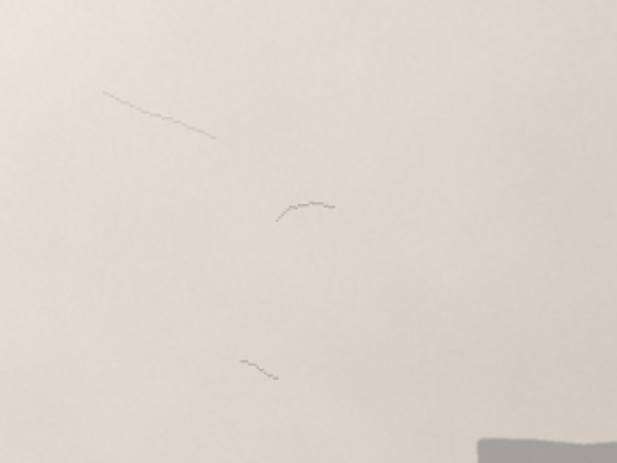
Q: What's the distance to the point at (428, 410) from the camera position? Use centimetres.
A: 17.7
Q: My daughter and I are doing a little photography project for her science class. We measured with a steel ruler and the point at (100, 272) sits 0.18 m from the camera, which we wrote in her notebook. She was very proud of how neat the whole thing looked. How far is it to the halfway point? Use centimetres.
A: 9
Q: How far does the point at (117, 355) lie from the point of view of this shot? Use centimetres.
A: 18.4
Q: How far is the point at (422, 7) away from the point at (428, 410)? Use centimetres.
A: 5.5
